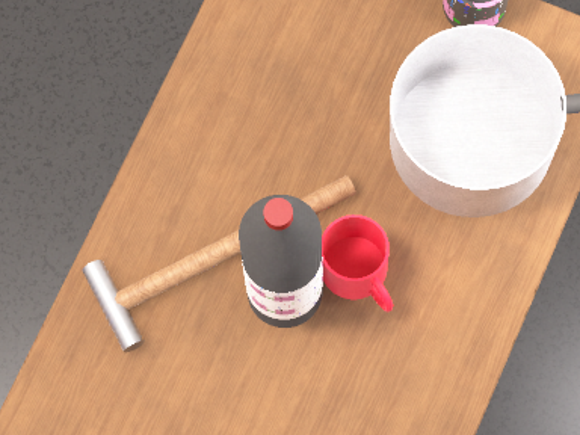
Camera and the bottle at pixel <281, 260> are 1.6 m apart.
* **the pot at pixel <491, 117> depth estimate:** 1.83 m
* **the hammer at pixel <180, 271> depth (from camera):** 1.78 m
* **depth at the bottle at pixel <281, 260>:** 1.6 m
